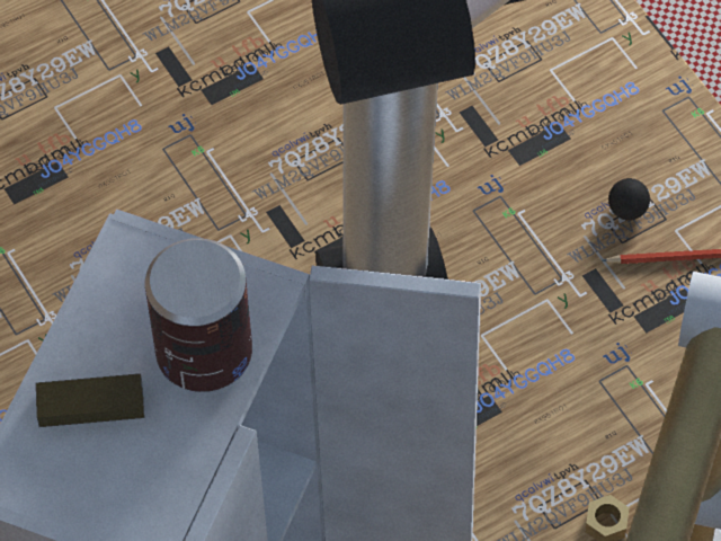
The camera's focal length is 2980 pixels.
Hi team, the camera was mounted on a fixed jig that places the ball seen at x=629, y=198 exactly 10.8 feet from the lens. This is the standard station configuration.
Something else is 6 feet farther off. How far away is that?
It works out to 16.8 feet.

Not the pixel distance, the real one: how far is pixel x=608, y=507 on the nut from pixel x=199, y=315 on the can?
I get 2.9 feet.

